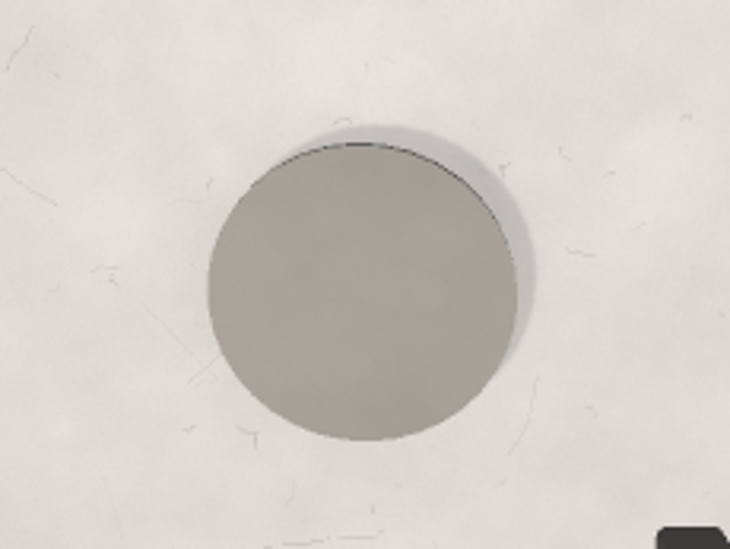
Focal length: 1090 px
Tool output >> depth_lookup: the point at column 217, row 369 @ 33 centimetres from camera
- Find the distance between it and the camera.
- 33 centimetres
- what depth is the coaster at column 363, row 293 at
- About 31.5 centimetres
